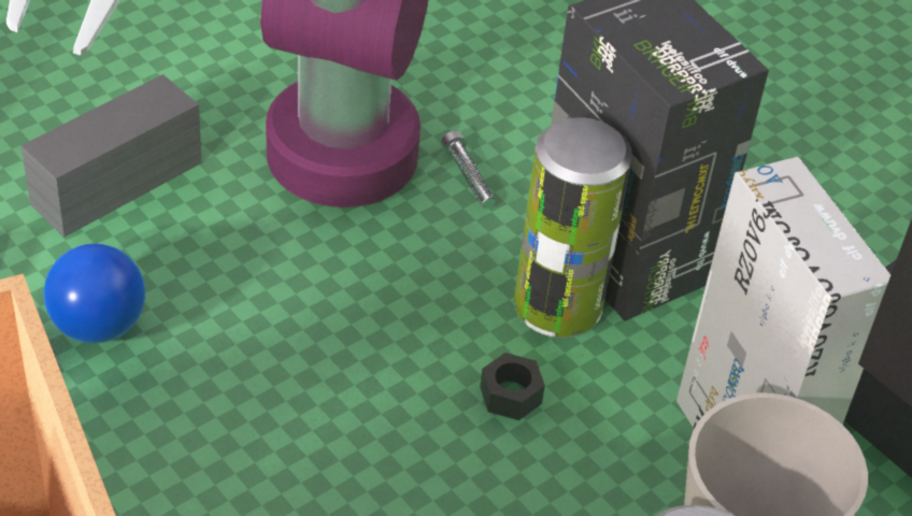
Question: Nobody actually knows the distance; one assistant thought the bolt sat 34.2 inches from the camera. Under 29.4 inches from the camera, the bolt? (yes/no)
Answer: no

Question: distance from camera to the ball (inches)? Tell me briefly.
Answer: 37.9 inches, roughly.

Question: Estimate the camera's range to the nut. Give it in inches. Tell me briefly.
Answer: It's about 39.3 inches away.

